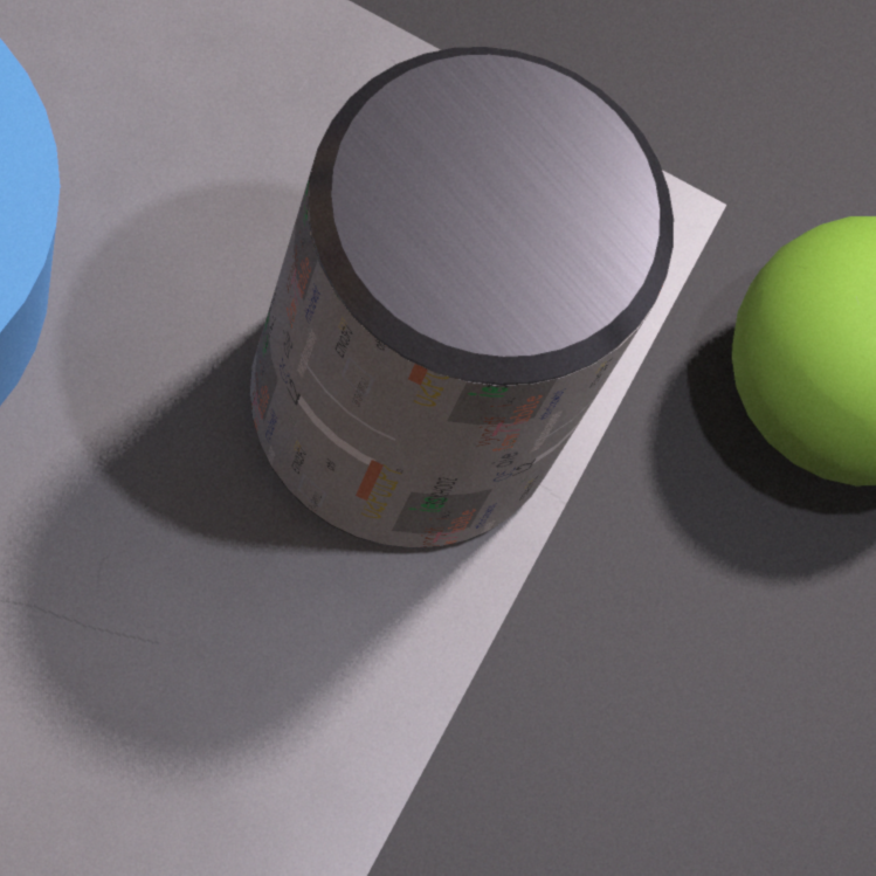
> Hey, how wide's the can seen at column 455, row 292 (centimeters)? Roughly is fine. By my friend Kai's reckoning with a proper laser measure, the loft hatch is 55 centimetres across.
Roughly 7 centimetres.
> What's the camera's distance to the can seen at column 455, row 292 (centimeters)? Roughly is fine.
52 centimetres or so.
